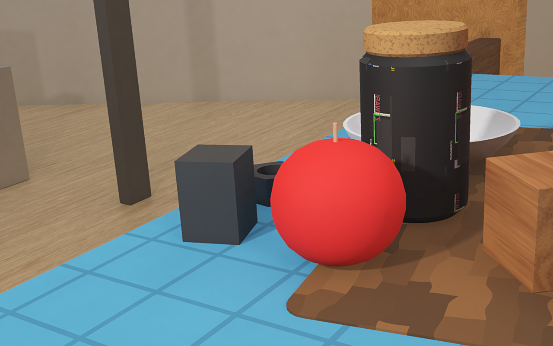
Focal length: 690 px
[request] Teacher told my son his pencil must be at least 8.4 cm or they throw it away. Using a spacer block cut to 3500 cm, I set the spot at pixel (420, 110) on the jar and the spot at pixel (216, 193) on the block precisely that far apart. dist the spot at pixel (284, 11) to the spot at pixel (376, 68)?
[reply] 359.3 cm
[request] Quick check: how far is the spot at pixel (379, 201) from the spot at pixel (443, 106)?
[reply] 9.2 cm
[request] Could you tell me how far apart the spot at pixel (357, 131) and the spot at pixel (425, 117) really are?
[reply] 17.5 cm
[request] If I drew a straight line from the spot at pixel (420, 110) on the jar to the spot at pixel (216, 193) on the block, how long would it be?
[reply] 3500 cm can't be right. It looks like about 13.1 cm.
